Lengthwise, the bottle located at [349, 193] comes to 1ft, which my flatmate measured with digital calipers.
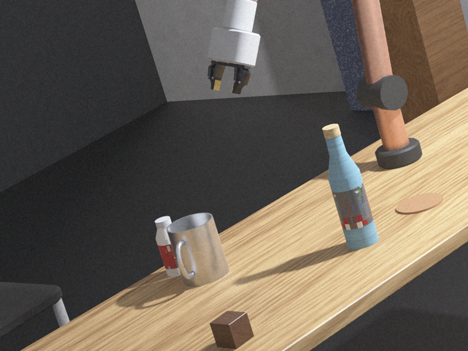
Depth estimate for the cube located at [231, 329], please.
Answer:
10.4ft
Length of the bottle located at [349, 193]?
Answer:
1ft
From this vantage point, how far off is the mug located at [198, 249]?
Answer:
11.7ft
